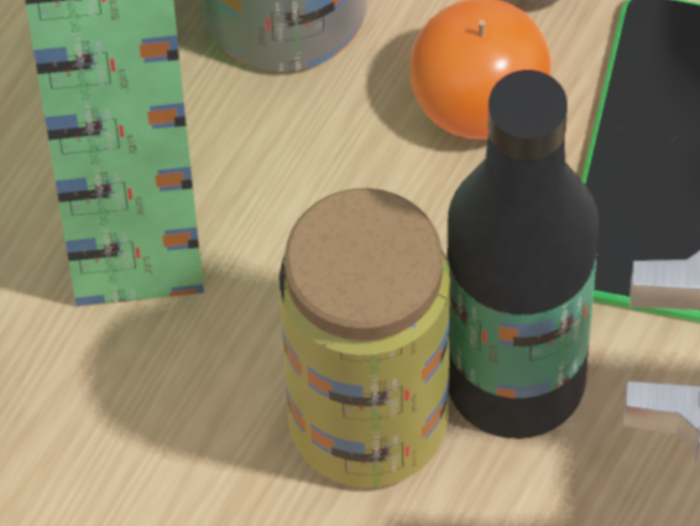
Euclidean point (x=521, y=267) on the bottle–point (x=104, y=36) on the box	0.2 metres.
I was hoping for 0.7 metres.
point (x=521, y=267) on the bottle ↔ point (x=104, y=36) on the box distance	0.2 metres.
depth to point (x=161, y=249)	1.7 metres.
